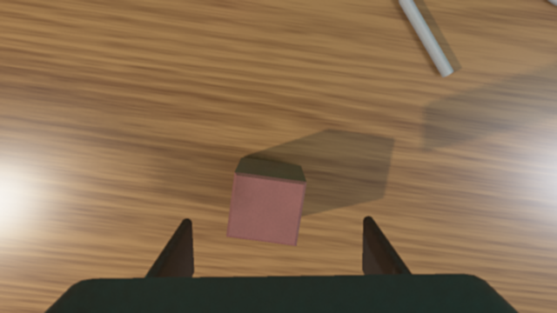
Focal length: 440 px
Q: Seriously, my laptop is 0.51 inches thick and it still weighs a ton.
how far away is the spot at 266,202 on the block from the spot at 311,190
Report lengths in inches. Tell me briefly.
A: Estimated: 2.1 inches.
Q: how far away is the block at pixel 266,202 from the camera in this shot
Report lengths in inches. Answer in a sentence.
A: The depth is 8.4 inches.
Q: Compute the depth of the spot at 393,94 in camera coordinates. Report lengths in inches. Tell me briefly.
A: Roughly 10 inches from the viewpoint.
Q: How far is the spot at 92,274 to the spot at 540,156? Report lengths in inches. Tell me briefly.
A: About 10.9 inches apart.
